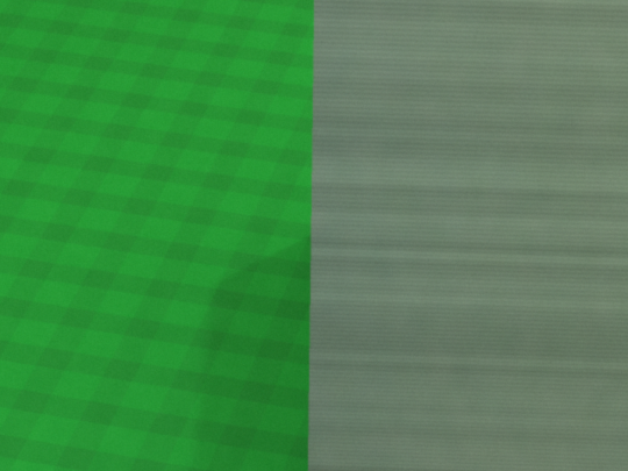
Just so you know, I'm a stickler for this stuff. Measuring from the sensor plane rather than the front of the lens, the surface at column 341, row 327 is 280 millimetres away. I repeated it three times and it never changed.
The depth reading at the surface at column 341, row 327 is 280 millimetres.
